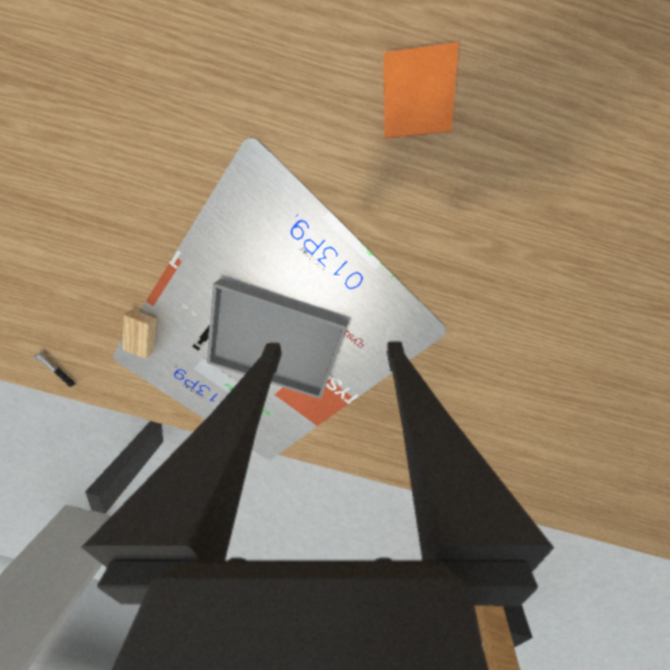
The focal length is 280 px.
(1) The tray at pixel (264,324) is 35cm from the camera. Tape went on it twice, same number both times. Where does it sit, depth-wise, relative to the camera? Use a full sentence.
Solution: In camera coordinates, the tray at pixel (264,324) has a depth of 35cm.
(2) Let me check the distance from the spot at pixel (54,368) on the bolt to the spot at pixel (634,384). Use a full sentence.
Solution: From the spot at pixel (54,368) on the bolt to the spot at pixel (634,384) it is 77.7cm.
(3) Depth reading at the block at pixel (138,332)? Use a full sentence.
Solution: The depth of the block at pixel (138,332) is 36.7cm.
